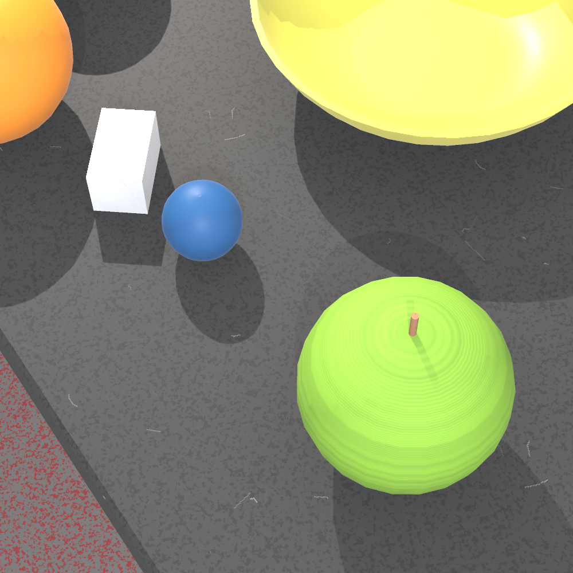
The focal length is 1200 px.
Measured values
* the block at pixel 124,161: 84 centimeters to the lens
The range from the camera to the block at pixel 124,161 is 84 centimeters.
